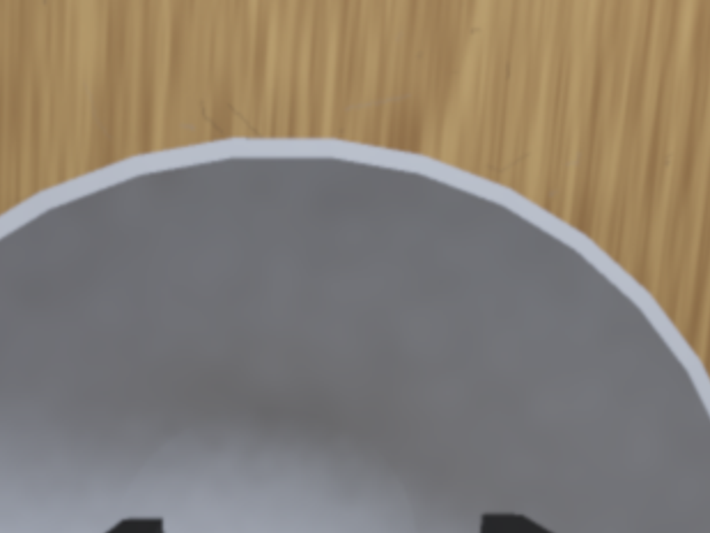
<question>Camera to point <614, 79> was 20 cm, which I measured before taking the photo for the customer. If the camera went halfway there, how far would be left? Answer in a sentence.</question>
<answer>That comes to 10 cm.</answer>
